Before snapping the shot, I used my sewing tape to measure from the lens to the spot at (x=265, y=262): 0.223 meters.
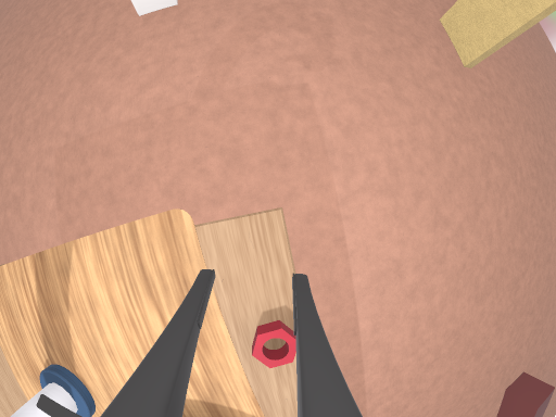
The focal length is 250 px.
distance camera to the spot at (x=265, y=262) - 0.223 meters.
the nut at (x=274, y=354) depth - 0.21 meters.
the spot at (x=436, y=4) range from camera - 1.07 meters.
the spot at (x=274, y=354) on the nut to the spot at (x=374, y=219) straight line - 0.828 meters.
